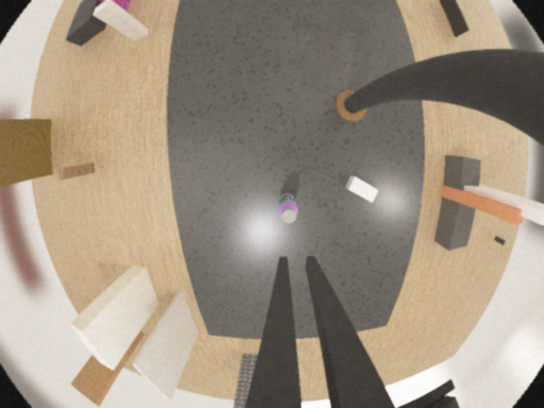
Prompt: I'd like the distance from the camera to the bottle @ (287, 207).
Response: 17.1 inches

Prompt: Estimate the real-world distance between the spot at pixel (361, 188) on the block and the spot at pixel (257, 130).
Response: 13 inches

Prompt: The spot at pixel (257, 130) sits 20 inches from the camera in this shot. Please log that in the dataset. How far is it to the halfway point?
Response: 10 inches

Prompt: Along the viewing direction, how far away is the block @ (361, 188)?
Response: 19.9 inches

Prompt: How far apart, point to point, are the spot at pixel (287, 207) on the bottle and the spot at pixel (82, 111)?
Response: 103.2 inches

